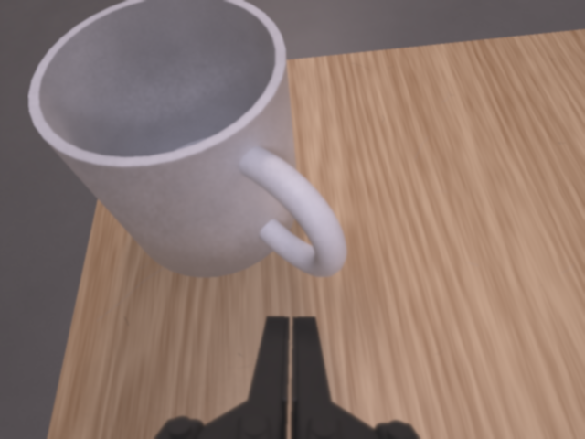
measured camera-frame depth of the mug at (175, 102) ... 0.18m.
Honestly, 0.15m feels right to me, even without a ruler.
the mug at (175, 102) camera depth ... 0.18m.
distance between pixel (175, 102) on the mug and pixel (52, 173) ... 0.08m.
